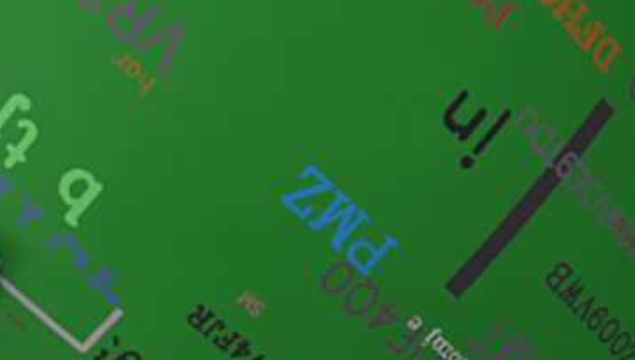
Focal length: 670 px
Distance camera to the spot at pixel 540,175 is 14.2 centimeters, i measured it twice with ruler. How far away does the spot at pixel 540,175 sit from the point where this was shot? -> 14.2 centimeters
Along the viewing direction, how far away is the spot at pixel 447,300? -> 14.4 centimeters
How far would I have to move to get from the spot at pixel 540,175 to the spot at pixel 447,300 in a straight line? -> 3.3 centimeters
